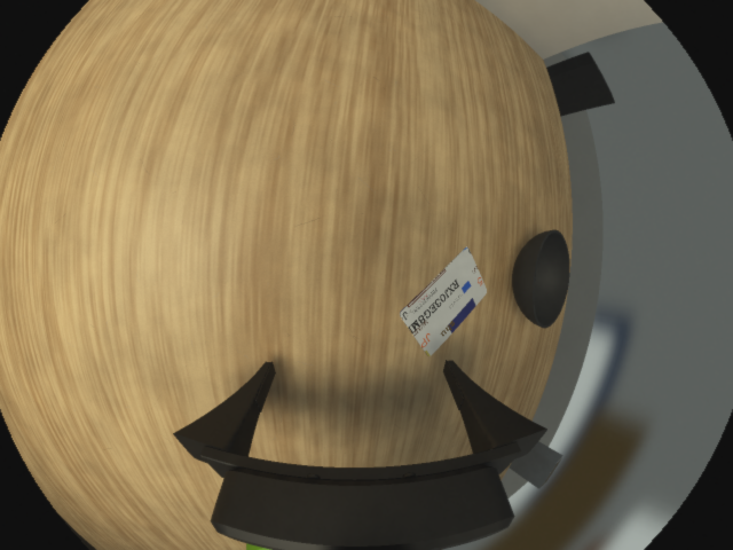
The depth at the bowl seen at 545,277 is 24 cm.
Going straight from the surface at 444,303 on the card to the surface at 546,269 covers 16.4 cm.
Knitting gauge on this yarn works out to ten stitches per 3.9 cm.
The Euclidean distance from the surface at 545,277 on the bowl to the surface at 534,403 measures 25.1 cm.
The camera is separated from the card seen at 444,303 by 19.3 cm.
